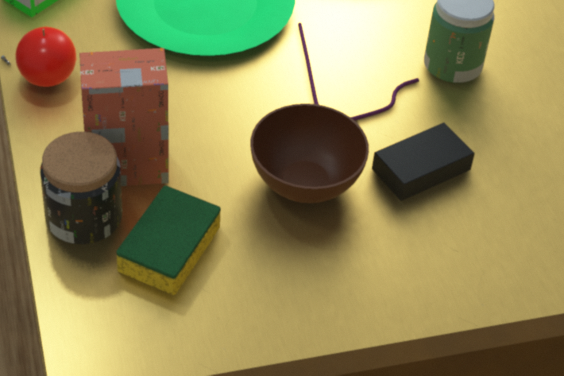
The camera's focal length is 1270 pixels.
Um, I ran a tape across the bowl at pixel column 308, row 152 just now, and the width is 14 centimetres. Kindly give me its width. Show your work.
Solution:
True size = 14.0 cm (your figure)
There's nothing to calculate: the width is 14.0 cm.
